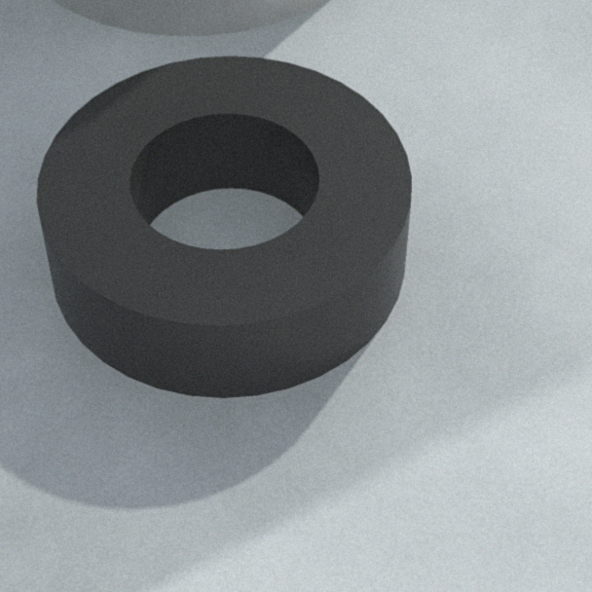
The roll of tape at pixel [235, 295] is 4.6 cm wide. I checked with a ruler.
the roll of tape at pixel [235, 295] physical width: 4.6 cm
